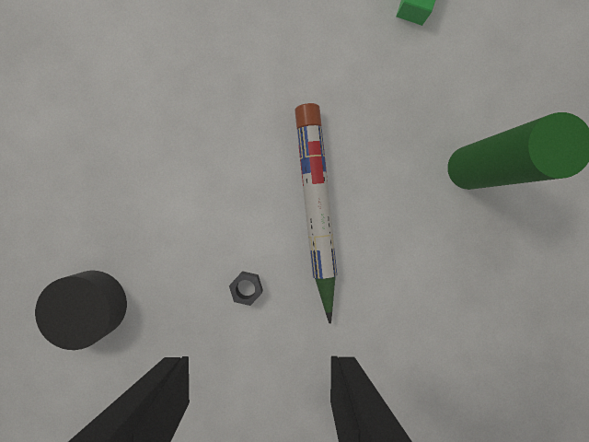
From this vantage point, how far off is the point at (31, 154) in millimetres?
232

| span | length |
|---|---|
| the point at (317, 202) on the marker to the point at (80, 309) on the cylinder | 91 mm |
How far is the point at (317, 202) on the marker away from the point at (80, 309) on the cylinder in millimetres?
91

